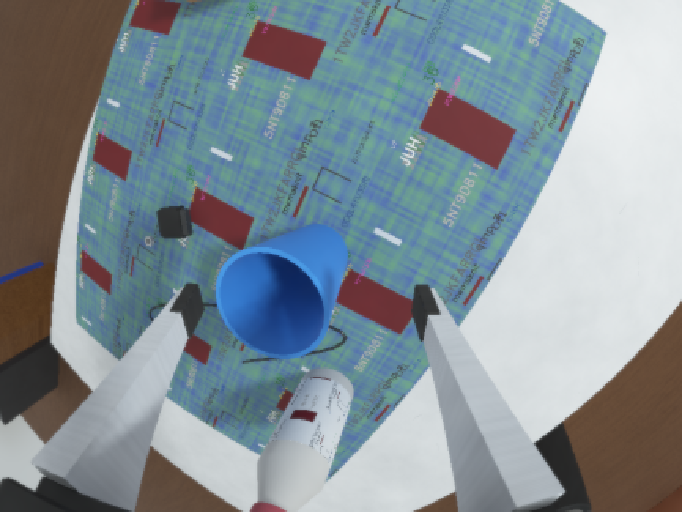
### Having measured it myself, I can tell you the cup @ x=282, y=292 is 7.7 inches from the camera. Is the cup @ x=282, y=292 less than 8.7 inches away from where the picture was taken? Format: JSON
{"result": true}

